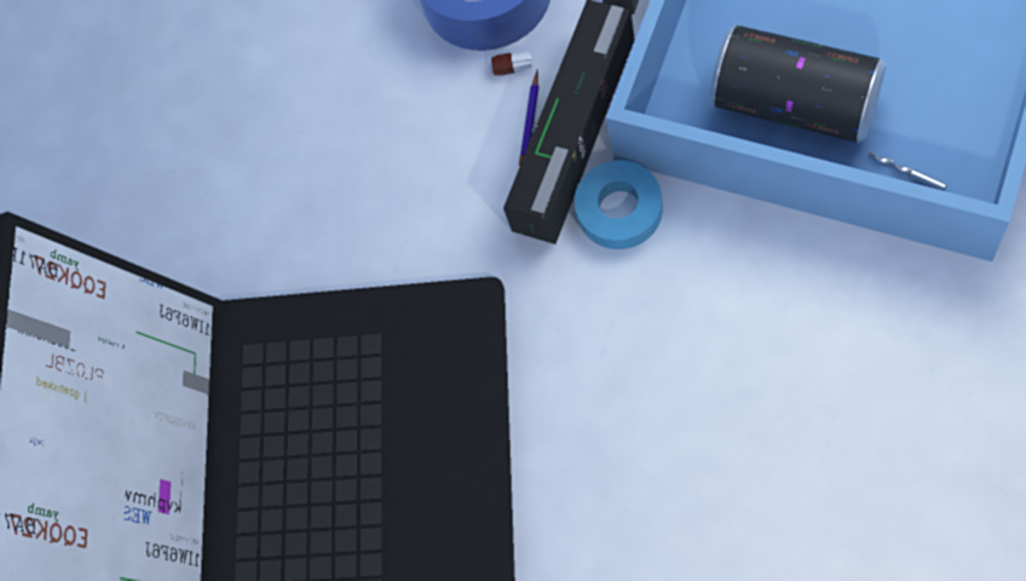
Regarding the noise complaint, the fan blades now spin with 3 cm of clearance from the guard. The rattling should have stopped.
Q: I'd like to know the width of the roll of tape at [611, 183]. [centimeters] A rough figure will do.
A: 7
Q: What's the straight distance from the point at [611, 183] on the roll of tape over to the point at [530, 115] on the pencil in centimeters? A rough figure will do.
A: 10
